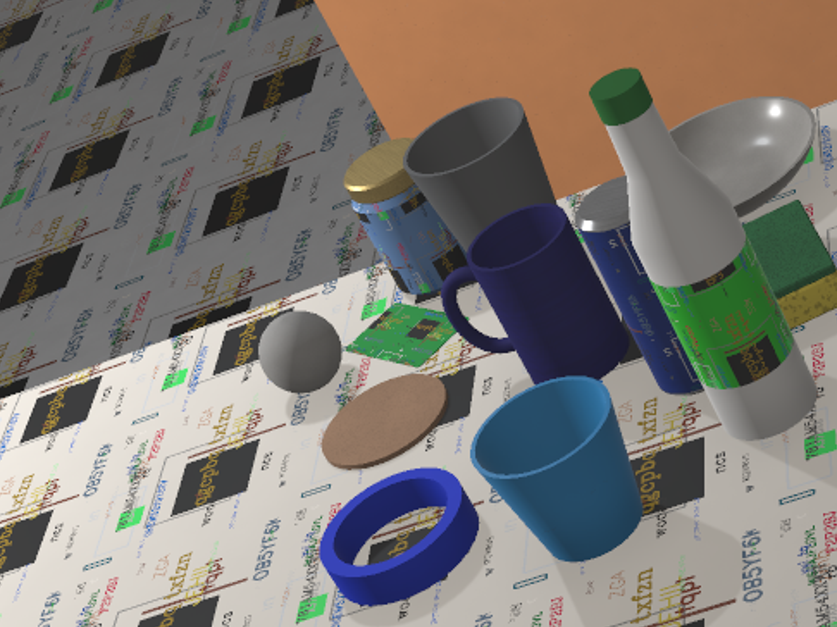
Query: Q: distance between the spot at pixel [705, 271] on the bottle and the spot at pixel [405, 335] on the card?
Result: 0.39 meters.
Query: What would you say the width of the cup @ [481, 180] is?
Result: 0.08 meters.
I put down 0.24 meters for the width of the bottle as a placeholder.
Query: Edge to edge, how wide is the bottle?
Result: 0.06 meters.
